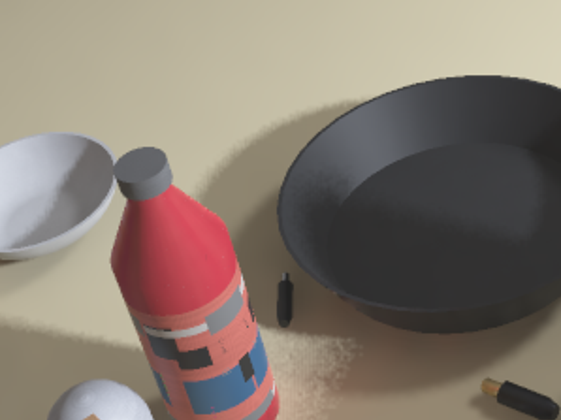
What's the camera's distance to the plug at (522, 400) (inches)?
34.2

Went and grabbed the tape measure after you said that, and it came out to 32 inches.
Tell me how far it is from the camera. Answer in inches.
32

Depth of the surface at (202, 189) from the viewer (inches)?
40.7

